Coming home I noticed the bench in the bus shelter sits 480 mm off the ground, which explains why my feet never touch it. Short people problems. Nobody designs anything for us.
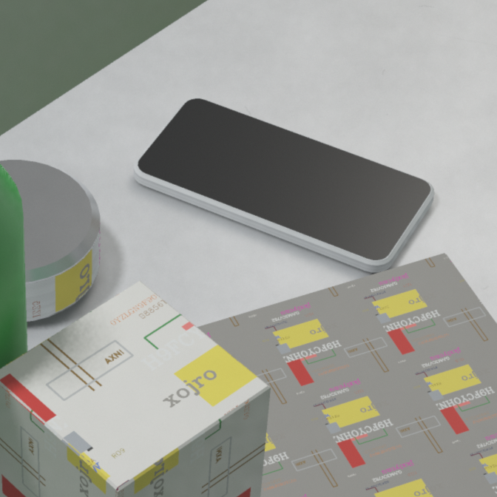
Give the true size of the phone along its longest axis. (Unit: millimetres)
approx. 143 mm
